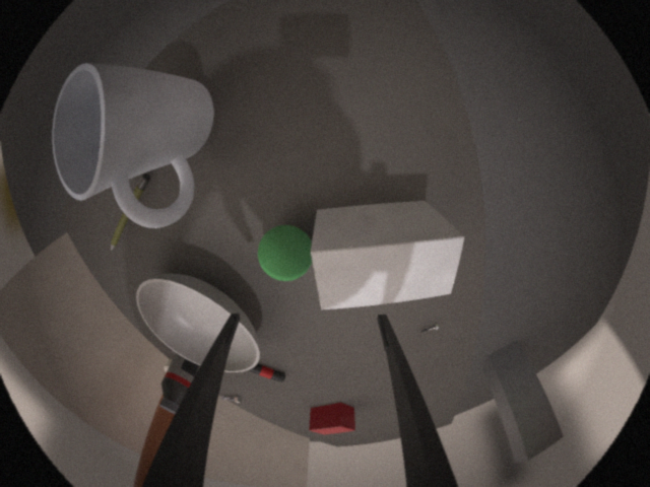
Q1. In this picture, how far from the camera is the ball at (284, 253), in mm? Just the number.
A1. 133

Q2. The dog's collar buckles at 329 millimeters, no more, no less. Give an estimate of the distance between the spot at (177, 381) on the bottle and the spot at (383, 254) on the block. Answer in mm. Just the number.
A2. 316

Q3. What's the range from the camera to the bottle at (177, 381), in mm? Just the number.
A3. 208

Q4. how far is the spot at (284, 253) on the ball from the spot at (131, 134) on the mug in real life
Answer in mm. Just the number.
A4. 109

